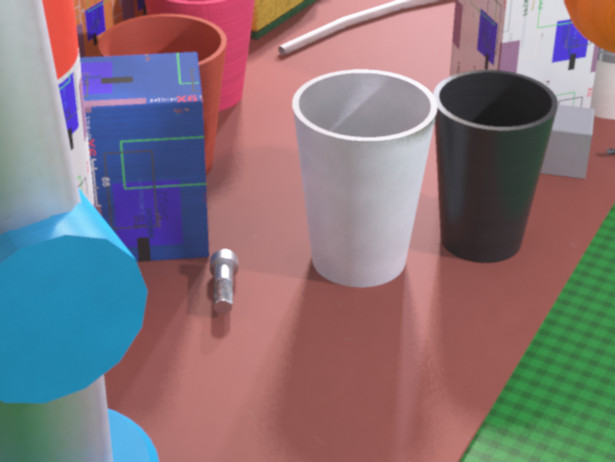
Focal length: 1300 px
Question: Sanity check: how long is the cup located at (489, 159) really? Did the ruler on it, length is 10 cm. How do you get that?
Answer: True span ≈ 10.0 cm (given)
Answer: 10.0 cm
